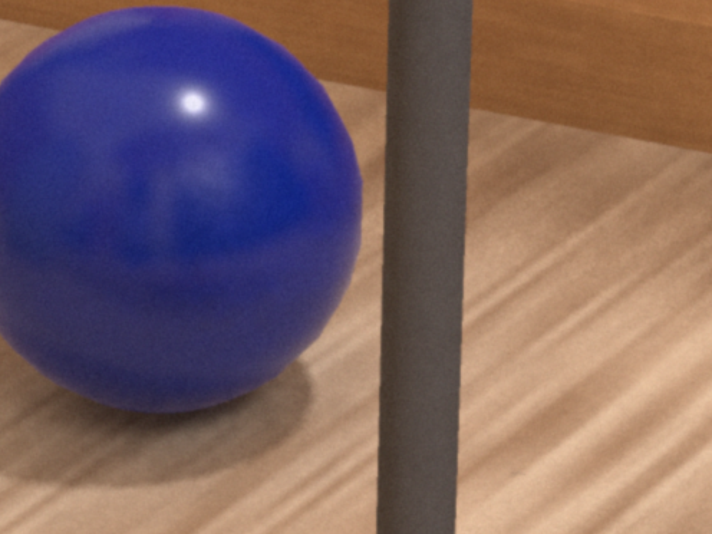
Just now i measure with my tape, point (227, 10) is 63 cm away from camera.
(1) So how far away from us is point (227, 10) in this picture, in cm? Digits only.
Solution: 63
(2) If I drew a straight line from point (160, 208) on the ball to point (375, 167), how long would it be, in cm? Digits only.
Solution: 9
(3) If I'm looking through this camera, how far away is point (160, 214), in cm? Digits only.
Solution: 51.9
